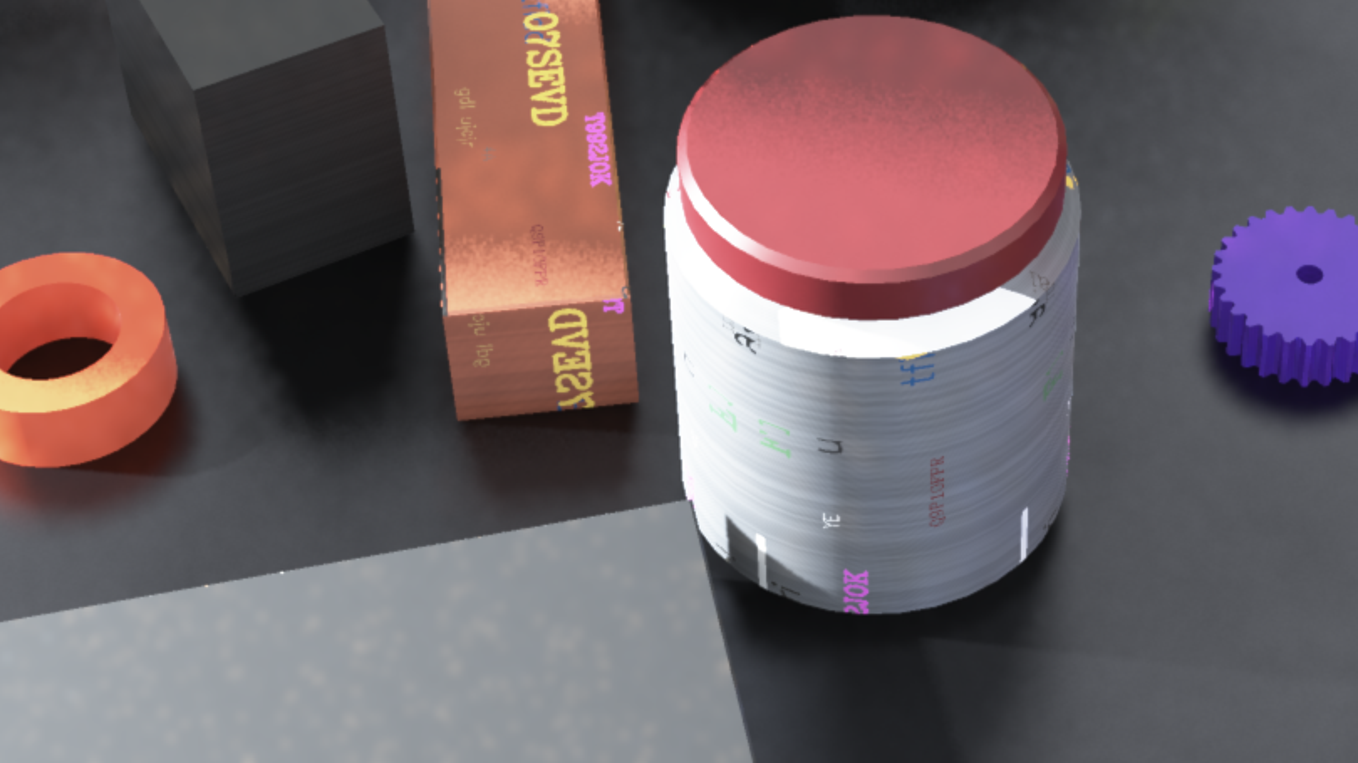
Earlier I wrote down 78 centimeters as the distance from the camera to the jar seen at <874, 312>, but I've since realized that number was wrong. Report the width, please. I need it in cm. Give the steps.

Distance ≈ 69.0 cm
Opposite edges: (671, 314), (1075, 314)
Size in the image = 1075 - 671 = 404 px
Focal length ≈ 3220 px
Physical size = distance · size in the image / focal length = 69.0 · 404 / 3220 = 8.7 cm
